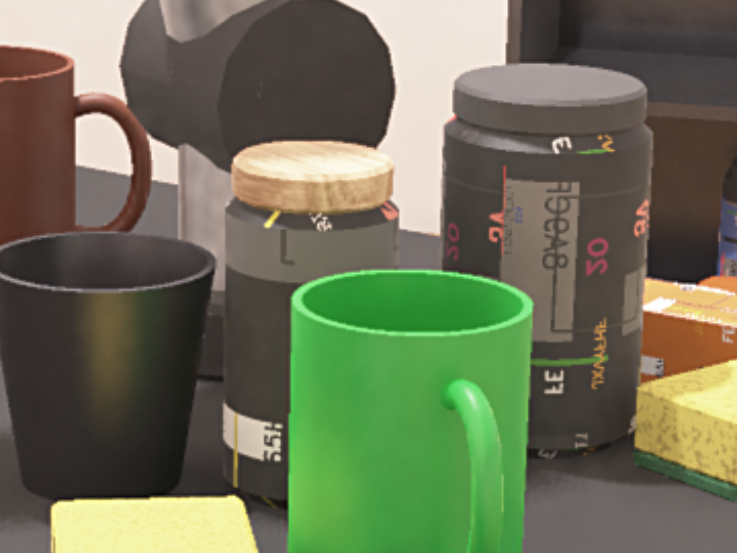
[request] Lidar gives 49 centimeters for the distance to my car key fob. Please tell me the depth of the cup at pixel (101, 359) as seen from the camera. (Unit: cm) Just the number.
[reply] 100.1
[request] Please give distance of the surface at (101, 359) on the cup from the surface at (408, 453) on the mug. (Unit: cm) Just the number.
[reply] 15.9
